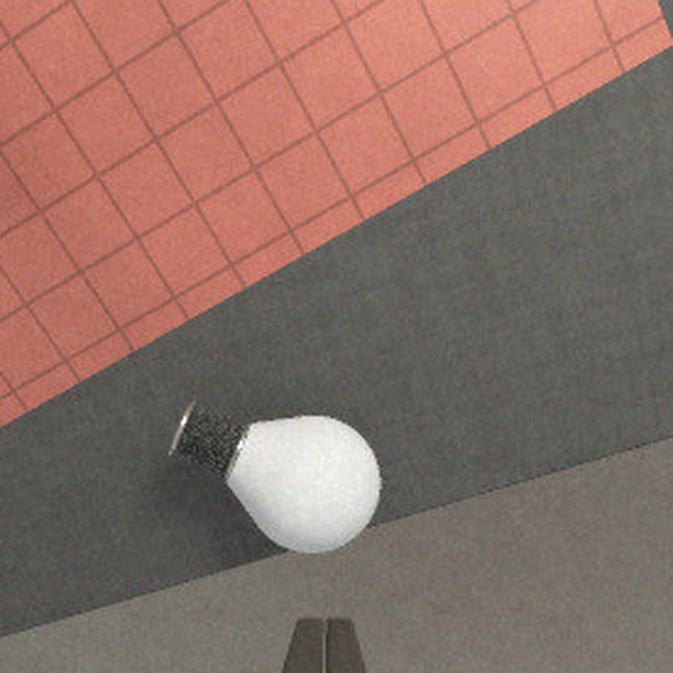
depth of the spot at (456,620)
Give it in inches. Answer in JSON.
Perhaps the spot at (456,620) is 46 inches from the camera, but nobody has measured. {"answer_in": 49.9}
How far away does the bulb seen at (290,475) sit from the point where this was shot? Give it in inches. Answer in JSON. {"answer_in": 10.7}
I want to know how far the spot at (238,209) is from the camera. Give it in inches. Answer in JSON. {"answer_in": 11.7}
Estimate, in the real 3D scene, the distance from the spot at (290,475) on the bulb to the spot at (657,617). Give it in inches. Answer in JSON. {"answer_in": 49}
